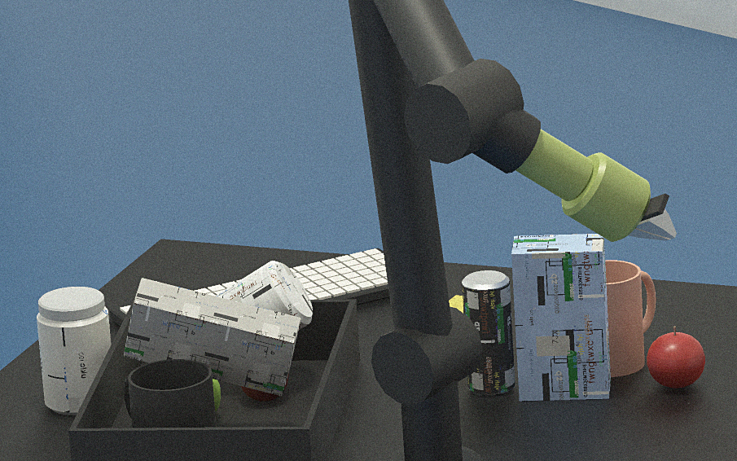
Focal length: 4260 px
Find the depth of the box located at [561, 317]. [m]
4.7 m.
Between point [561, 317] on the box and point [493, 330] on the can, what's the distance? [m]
0.08 m.
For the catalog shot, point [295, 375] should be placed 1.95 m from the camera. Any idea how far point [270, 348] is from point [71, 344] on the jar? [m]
0.26 m.
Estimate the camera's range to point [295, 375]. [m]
4.85 m.
